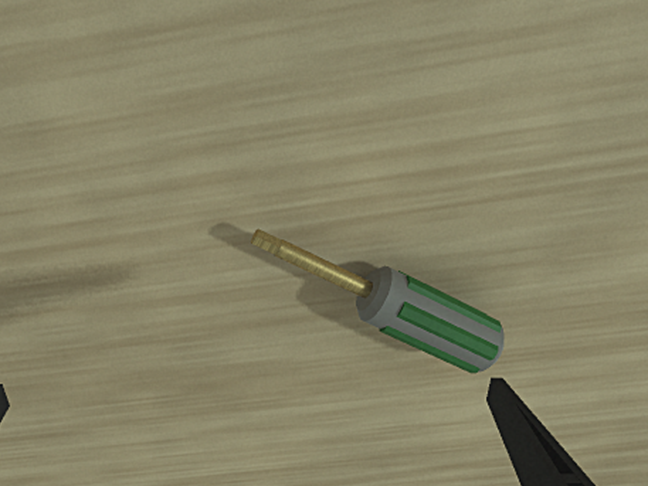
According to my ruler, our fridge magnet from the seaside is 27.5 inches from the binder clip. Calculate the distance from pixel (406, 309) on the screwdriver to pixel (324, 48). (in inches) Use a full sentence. Pixel (406, 309) on the screwdriver and pixel (324, 48) are 3.8 inches apart.
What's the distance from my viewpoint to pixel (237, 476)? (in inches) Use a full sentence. Along the camera's viewing axis, pixel (237, 476) is 10.7 inches out.
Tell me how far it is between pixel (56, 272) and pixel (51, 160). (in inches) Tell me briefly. Straight-line distance, pixel (56, 272) to pixel (51, 160): 2 inches.
